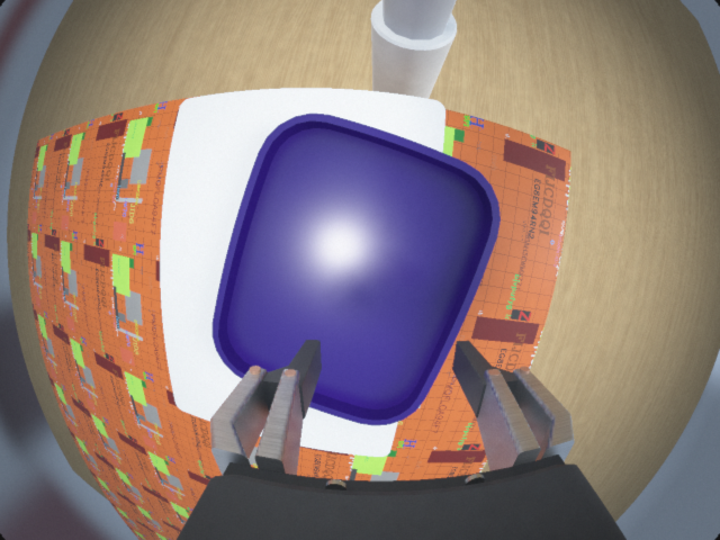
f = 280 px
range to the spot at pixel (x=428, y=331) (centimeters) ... 26
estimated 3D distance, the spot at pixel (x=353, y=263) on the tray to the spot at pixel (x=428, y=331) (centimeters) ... 9.7
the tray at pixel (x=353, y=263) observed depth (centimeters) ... 25.4
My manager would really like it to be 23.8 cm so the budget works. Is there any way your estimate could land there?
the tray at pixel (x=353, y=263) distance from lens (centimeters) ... 25.4
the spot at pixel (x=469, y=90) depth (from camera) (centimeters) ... 104.4
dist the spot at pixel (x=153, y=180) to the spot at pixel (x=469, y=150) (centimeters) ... 35.2
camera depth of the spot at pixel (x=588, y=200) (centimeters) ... 108.1
